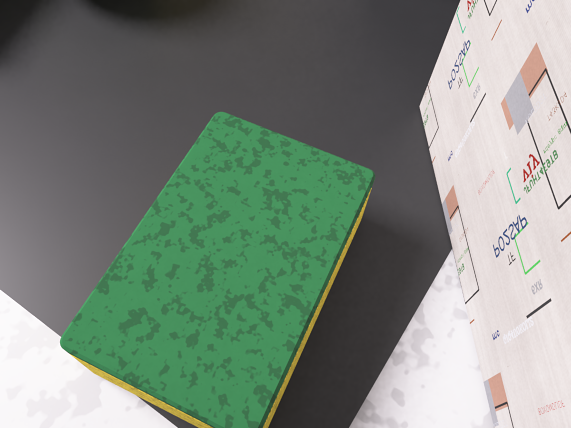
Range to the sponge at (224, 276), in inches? 6.7
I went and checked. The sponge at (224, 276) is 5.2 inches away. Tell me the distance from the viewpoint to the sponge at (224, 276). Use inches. 5.2
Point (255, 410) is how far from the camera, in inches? 4.6
